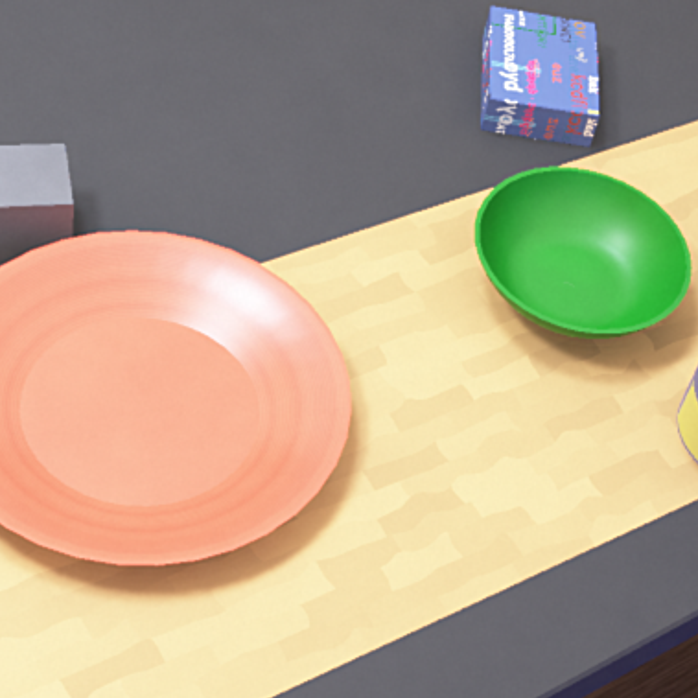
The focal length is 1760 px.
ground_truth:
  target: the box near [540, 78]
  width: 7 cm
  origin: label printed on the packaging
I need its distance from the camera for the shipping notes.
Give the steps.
Actual size ≈ 7.0 cm (your figure)
Endpoints: (484, 68), (596, 85)
Size in pixels = √((596 − 484)² + (85 − 68)²) = 113 px
Distance = focal length × actual size / size in pixels = 1760 × 7.0 / 113 = 109.0 cm
